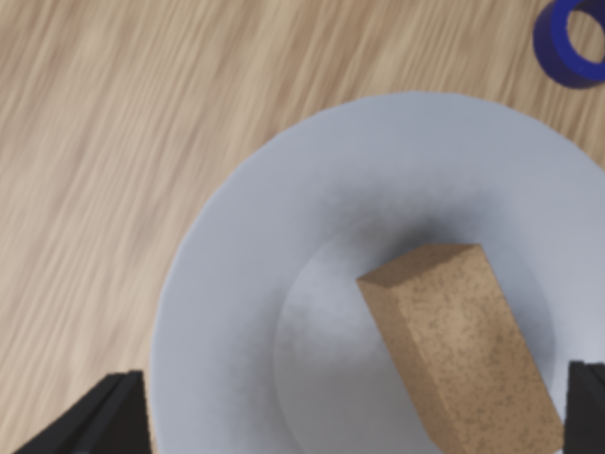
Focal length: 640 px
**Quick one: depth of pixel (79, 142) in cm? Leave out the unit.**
28.5

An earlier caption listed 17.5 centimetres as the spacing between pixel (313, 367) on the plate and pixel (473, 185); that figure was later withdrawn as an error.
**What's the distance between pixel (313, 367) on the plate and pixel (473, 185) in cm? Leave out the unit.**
11.2

